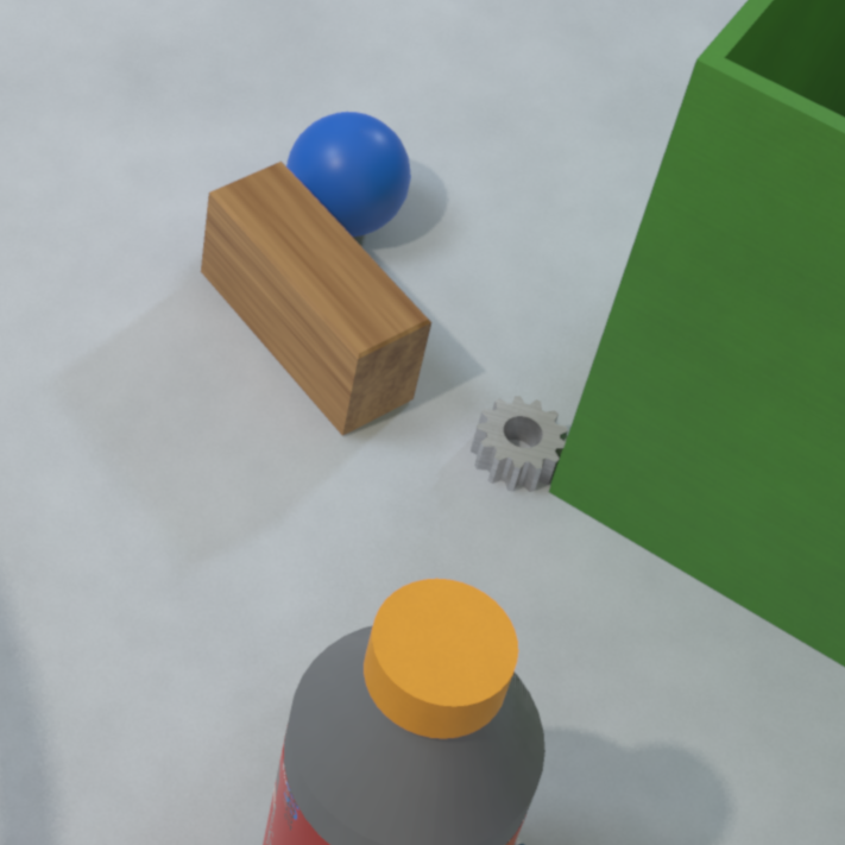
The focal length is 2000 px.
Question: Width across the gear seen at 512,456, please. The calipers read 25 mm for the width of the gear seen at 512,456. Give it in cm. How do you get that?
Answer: Actual size ~ 2.5 cm (given)
No estimate is needed, so the answer is 2.5 cm.
